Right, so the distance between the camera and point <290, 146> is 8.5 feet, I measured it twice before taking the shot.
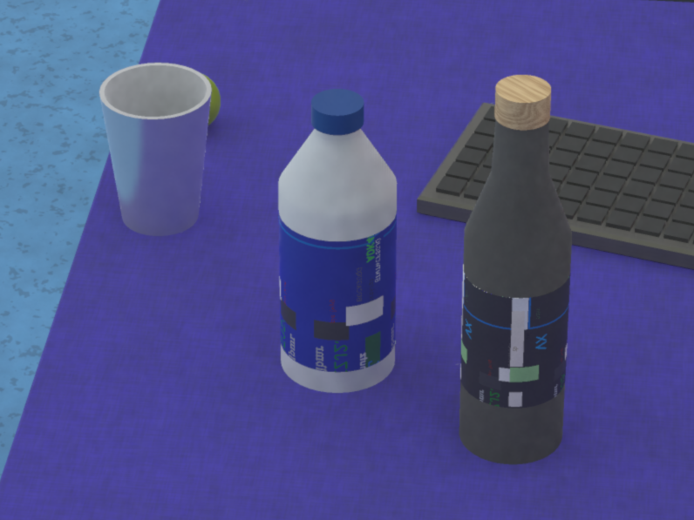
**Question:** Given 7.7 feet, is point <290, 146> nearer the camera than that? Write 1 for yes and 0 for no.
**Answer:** 0

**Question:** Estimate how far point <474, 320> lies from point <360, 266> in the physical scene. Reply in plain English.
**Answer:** Taking depth into account, point <360, 266> and point <474, 320> are 0.4 feet apart.

